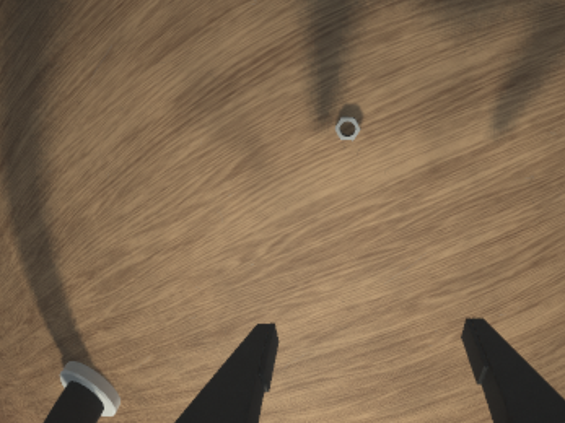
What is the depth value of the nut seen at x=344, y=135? 19.1 centimeters
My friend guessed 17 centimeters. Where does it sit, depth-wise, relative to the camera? 19.1 centimeters
